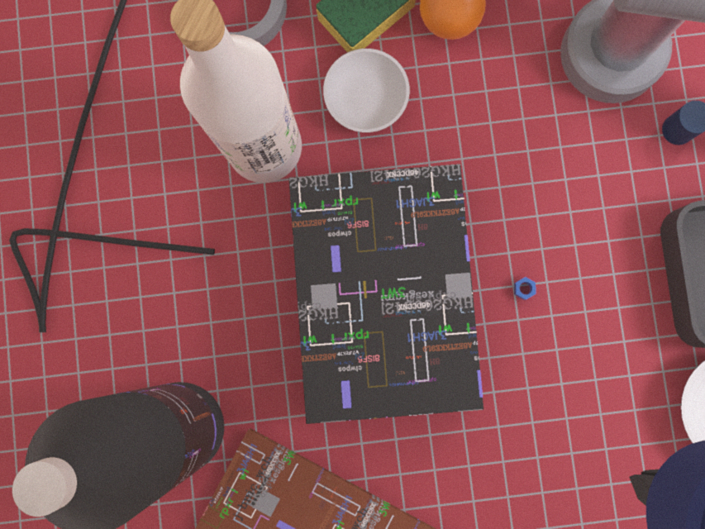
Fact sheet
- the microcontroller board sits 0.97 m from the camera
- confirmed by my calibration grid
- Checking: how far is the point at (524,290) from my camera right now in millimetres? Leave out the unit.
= 742
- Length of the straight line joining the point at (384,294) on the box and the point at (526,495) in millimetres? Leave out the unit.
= 242
